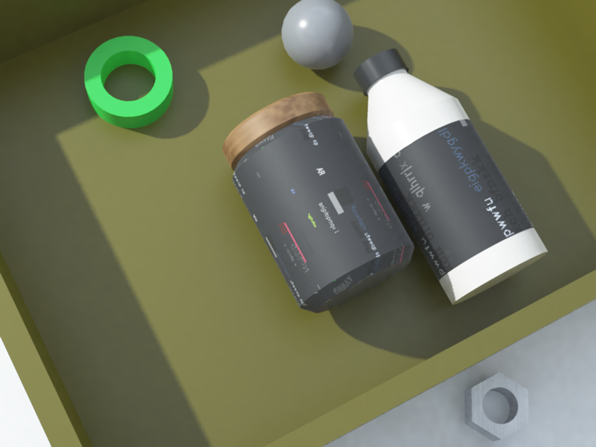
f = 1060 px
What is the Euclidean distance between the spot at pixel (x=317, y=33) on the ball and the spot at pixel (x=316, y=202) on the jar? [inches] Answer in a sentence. The 3D distance between the spot at pixel (x=317, y=33) on the ball and the spot at pixel (x=316, y=202) on the jar comes to 4.5 inches.
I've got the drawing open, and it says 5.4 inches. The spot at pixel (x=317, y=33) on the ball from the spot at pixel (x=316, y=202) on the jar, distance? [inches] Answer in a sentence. The 3D distance between the spot at pixel (x=317, y=33) on the ball and the spot at pixel (x=316, y=202) on the jar comes to 5.4 inches.
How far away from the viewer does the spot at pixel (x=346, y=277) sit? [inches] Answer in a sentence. The distance from the camera to the spot at pixel (x=346, y=277) is 25.7 inches.
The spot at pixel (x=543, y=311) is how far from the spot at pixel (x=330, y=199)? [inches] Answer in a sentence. As the crow flies, the spot at pixel (x=330, y=199) to the spot at pixel (x=543, y=311) is 5.8 inches.
